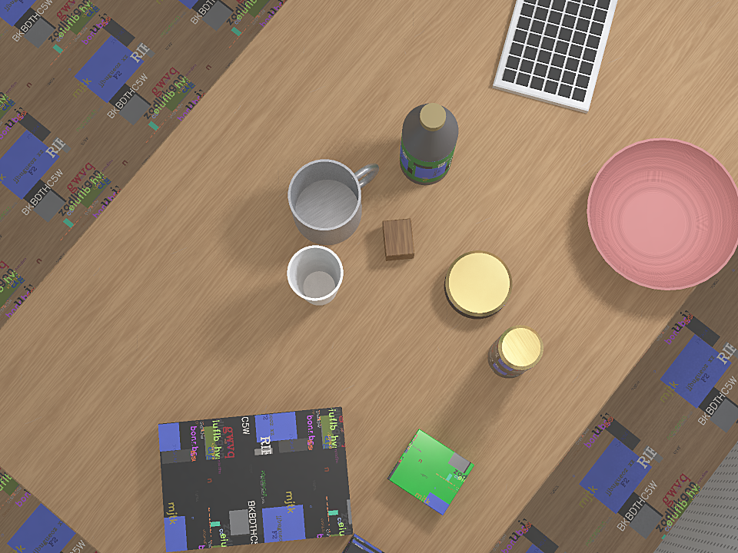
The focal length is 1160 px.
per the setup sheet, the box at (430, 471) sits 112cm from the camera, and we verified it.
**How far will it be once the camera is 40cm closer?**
It works out to 72cm.

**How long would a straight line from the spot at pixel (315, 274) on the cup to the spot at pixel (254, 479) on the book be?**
It comes to 21cm.

